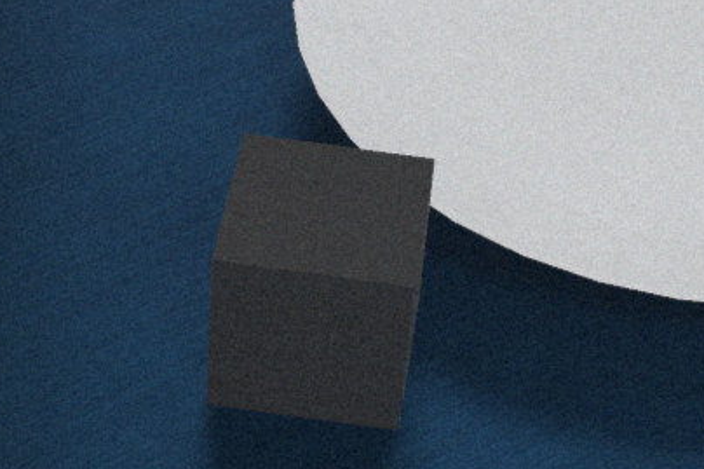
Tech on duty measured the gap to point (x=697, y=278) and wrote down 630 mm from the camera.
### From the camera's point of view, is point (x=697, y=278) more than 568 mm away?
yes

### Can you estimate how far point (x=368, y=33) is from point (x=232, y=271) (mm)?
Straight line: 136 mm.

